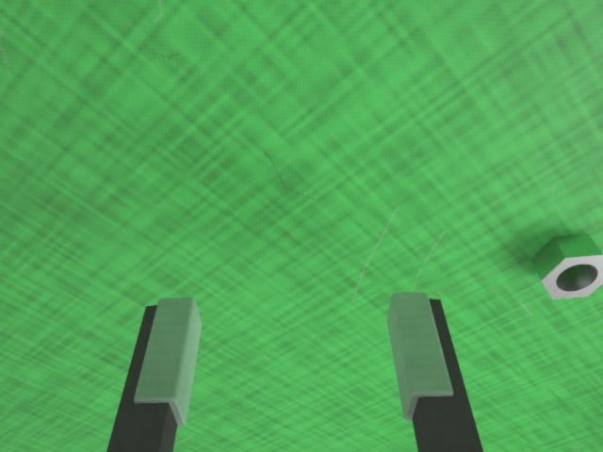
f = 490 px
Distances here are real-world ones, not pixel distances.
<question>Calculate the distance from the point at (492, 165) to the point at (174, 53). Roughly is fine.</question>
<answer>9 cm</answer>
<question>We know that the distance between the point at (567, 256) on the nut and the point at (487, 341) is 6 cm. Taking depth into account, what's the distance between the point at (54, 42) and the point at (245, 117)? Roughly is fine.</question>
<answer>5 cm</answer>
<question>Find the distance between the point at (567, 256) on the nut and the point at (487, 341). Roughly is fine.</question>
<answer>6 cm</answer>
